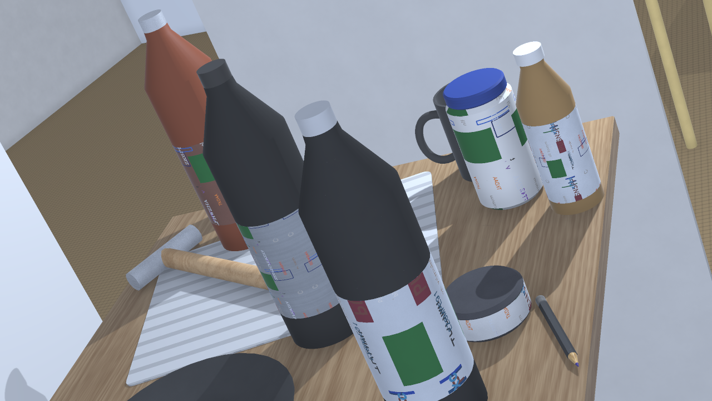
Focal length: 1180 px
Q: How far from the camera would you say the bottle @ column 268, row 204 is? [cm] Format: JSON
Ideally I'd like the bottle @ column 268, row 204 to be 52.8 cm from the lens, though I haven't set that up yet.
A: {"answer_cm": 114.4}
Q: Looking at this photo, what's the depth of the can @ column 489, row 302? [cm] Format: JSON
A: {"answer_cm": 111.6}
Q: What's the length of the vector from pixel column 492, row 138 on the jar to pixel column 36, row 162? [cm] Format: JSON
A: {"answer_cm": 391}
